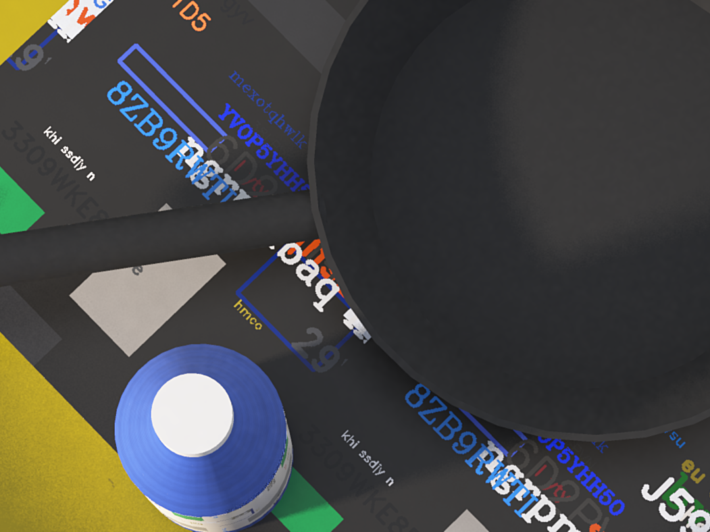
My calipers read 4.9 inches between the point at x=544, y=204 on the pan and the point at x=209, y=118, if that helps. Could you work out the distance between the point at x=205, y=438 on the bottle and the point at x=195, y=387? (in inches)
I get 0.6 inches.
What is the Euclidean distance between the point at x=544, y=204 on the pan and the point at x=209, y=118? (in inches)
I'll go with the given 4.9 inches.
